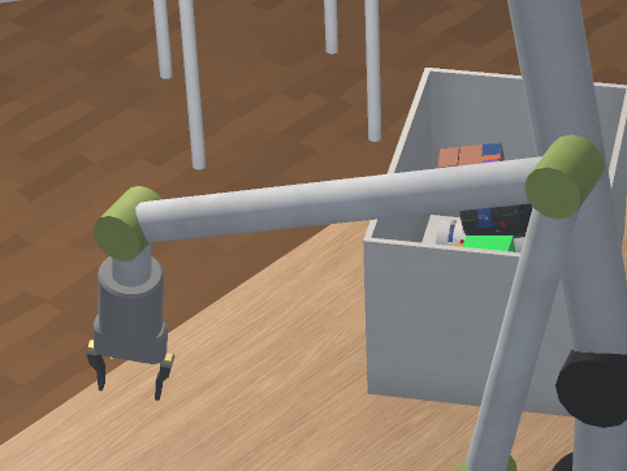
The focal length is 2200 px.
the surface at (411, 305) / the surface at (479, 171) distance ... 0.53 m
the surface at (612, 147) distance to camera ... 2.75 m
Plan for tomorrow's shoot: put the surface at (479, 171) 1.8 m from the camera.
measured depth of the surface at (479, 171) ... 1.98 m
